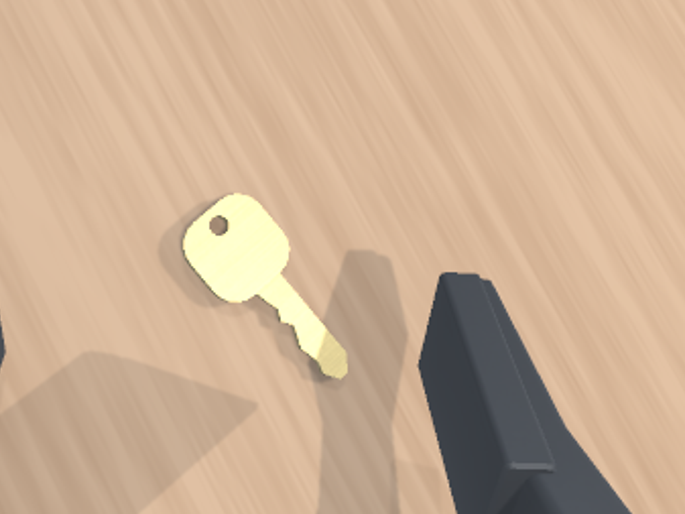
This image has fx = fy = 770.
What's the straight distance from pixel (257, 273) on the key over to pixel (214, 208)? I get 0.6 in.
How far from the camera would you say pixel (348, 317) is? 6.3 in from the camera.
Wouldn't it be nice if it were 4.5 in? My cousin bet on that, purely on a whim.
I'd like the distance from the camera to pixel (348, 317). Around 6.3 in.
